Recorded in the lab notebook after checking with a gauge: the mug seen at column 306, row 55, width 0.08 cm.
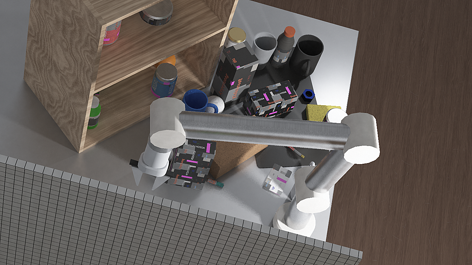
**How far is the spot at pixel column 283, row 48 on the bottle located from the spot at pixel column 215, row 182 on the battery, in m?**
0.45 m

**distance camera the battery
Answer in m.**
3.05 m

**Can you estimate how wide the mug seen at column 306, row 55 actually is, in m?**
I think there's been a mix-up: it looks like 0.08 m, not 0.08 cm.

